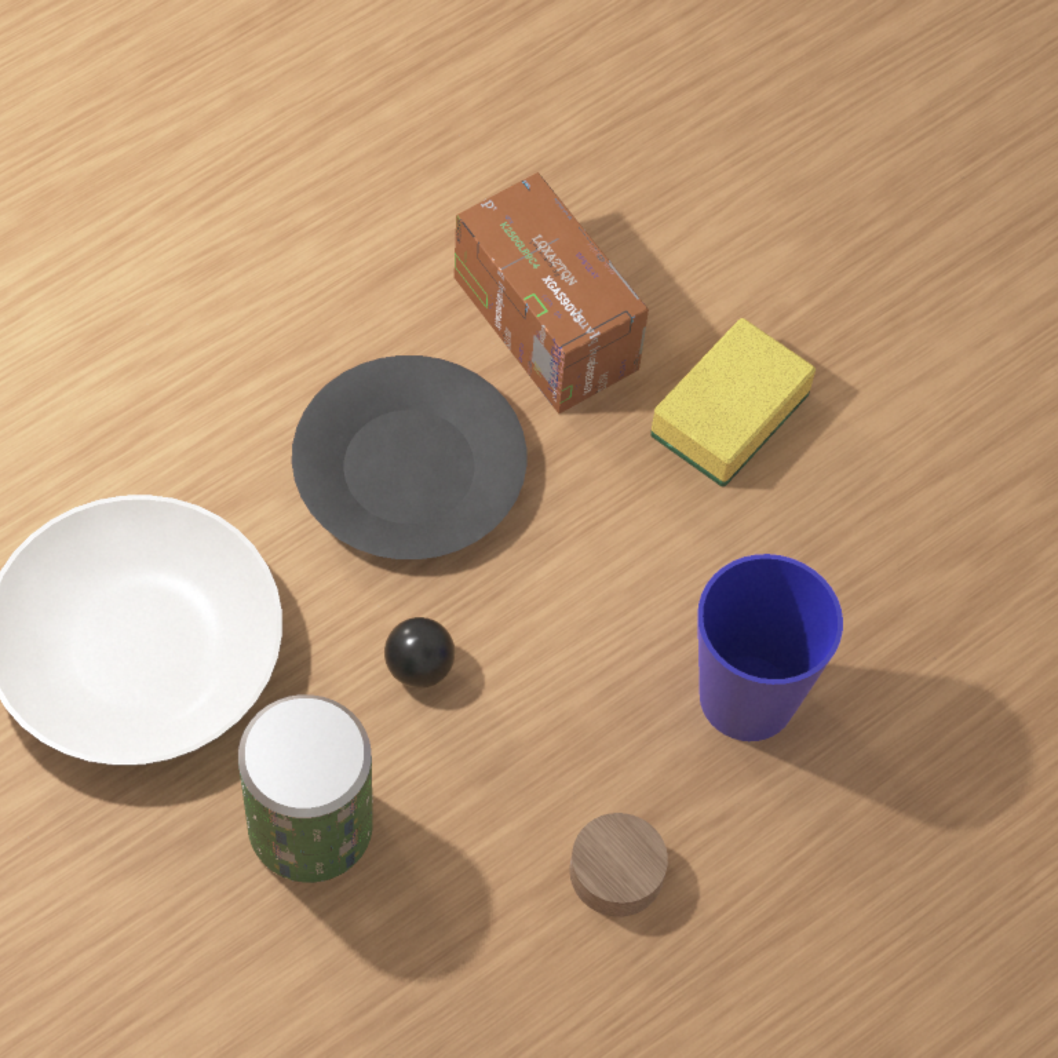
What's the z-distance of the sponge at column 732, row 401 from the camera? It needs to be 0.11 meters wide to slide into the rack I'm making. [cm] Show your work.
Actual size ≈ 6.4 cm
Opposite edges: (694, 367), (769, 436)
Size in pixels = √((769 - 694)² + (436 - 367)²) = 102 px
Focal length ≈ 2580 px
Distance = focal length · actual size / size in pixels = 2580 · 6.4 / 102 = 161.9 cm
